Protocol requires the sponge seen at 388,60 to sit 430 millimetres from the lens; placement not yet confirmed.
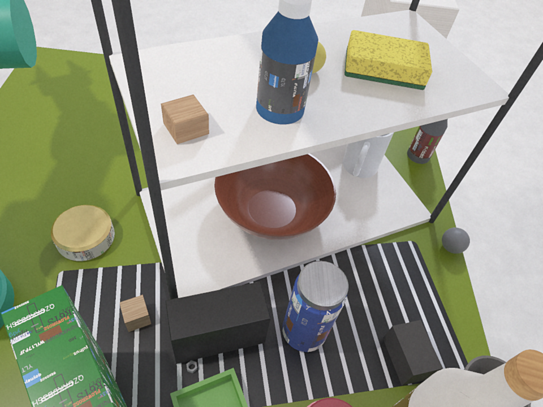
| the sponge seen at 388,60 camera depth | 522 millimetres |
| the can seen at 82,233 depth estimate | 636 millimetres |
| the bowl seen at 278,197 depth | 739 millimetres |
